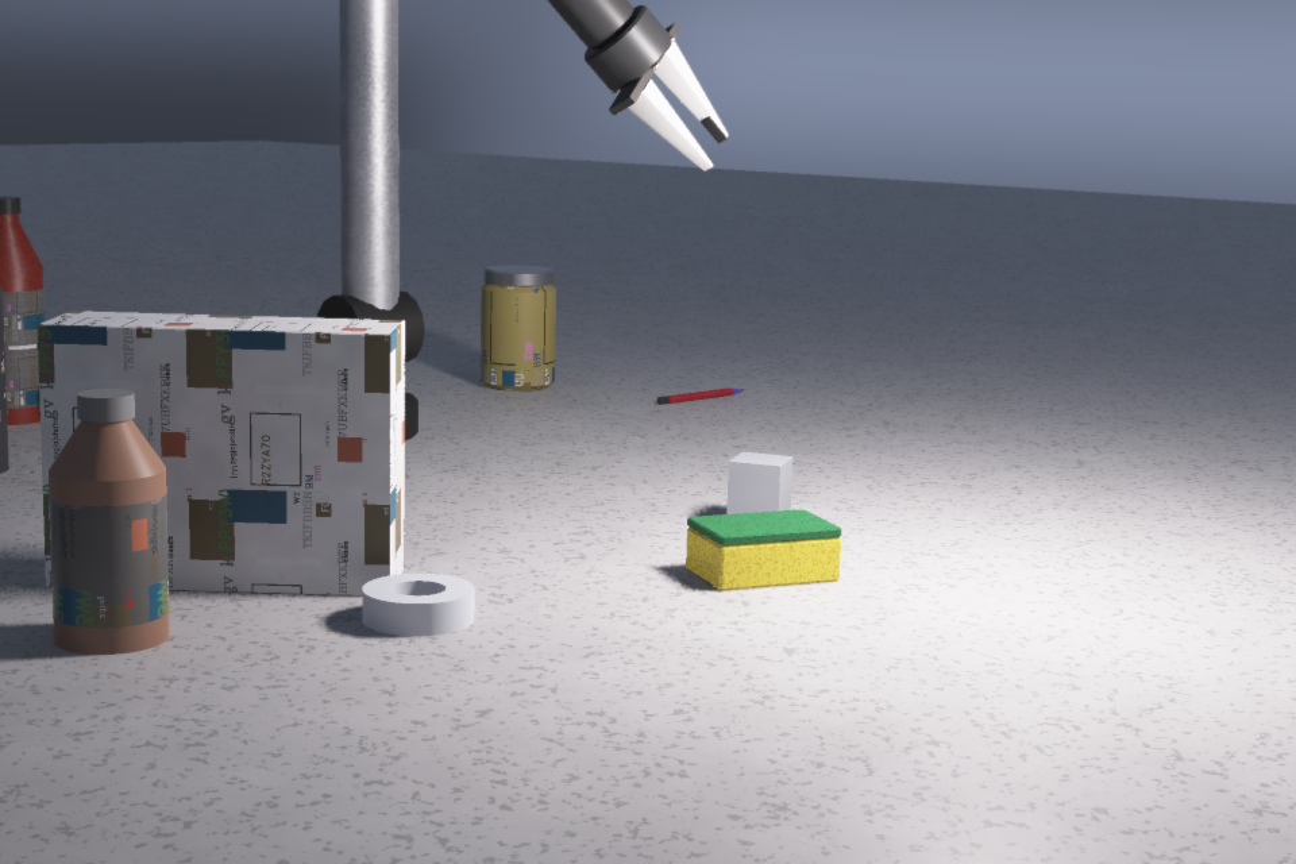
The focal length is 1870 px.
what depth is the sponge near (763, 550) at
~117 cm

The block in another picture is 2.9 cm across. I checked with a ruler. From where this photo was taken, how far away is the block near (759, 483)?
~132.3 cm

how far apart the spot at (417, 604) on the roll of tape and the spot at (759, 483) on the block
~34.7 cm

